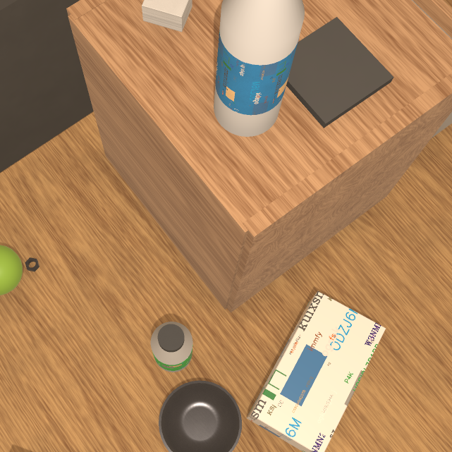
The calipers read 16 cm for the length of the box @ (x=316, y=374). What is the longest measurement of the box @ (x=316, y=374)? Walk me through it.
Real span ≈ 16.0 cm (given)
Answer: 16.0 cm
